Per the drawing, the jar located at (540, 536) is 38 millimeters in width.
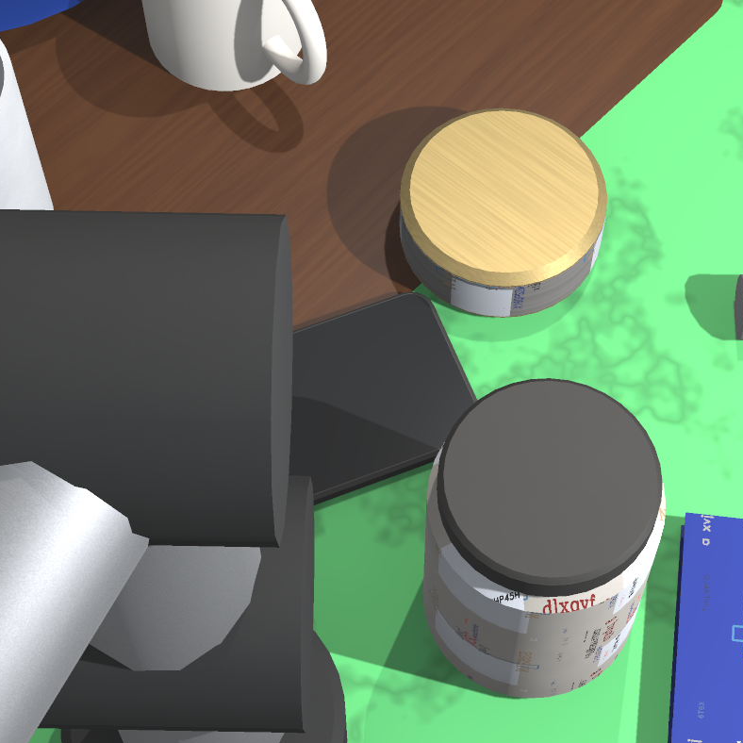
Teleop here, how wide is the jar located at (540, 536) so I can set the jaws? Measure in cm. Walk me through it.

Actual size = 3.8 cm (as stated)
There's nothing to calculate: the width is 3.8 cm.
